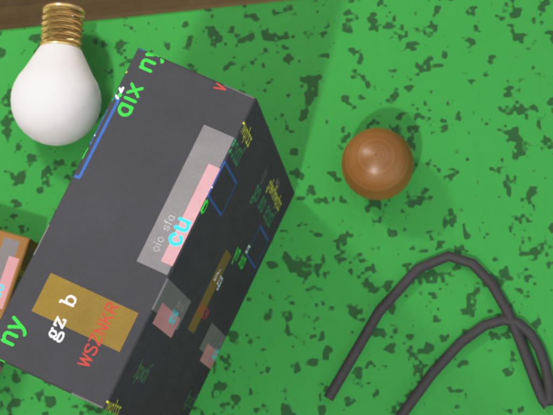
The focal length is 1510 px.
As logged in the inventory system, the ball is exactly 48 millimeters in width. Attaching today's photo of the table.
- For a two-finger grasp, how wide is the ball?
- 48 millimeters
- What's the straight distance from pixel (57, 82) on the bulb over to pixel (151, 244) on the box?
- roughly 242 millimeters
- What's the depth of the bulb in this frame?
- roughly 1007 millimeters
